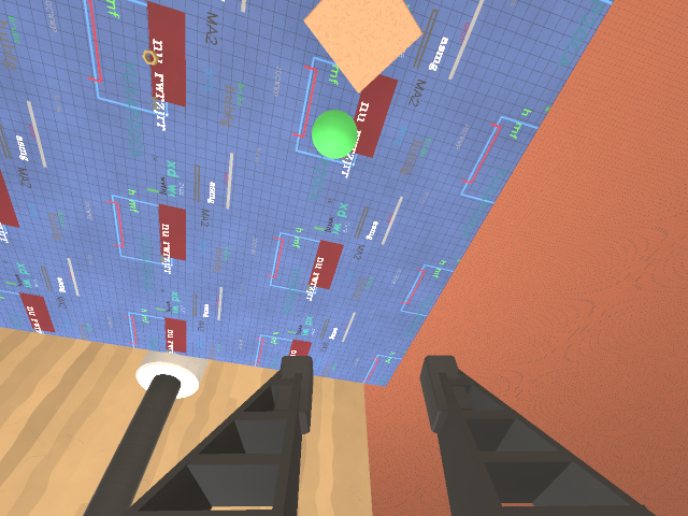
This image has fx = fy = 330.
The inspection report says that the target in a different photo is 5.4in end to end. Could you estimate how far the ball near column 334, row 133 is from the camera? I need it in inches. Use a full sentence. Seen from the camera, the ball near column 334, row 133 lies at a depth of 10.6in.
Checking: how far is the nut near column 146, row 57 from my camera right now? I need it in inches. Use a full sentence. Relative to the camera, the nut near column 146, row 57 sits at a depth of 10.5in.
